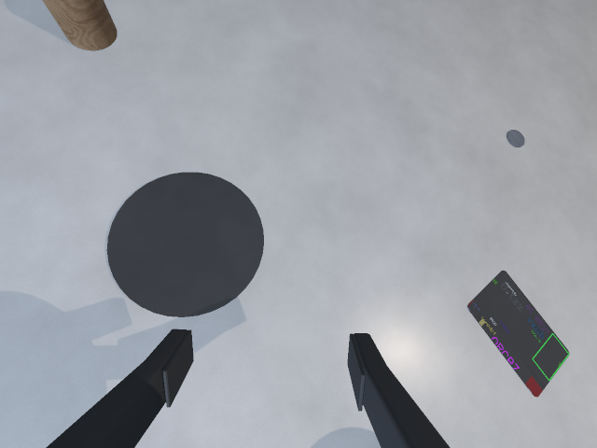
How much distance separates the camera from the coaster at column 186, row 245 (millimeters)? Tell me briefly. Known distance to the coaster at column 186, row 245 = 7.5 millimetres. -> About 196 millimetres, going by the photo. Is 7.5 millimetres a typo?
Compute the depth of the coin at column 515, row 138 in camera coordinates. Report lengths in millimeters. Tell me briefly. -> 290 millimetres, roughly.
